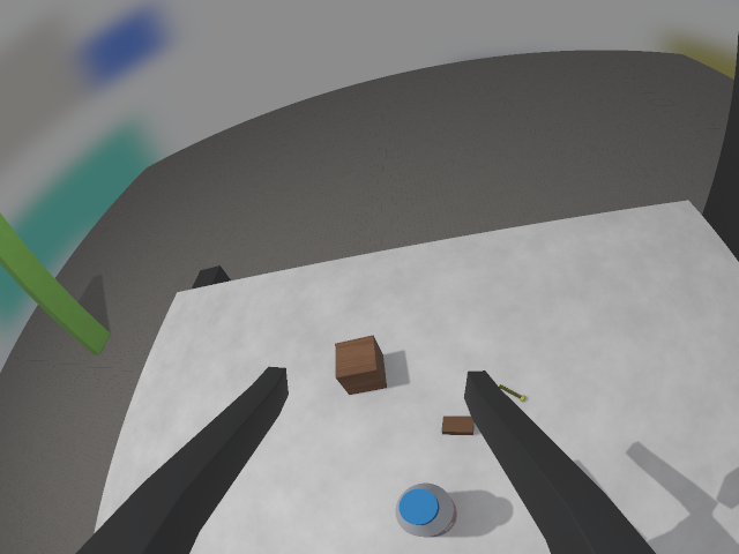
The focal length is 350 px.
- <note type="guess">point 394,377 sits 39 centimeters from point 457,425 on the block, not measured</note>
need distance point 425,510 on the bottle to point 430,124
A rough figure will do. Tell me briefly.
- Around 266 centimeters, point to point.
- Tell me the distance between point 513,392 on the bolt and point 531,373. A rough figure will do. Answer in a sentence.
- That's roughly 4 centimeters.
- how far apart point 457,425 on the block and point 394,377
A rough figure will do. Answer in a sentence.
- It comes to 11 centimeters.
